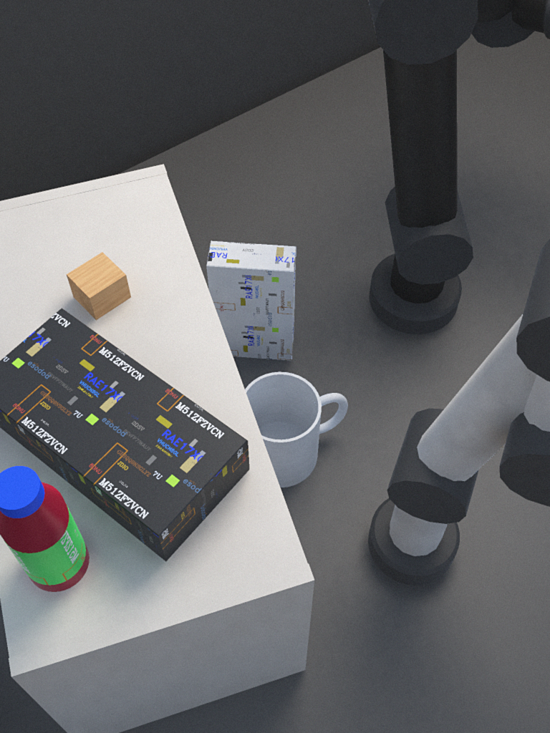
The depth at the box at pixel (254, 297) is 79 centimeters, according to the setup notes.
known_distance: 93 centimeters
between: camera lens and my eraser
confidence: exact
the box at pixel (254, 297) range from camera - 79 centimeters.
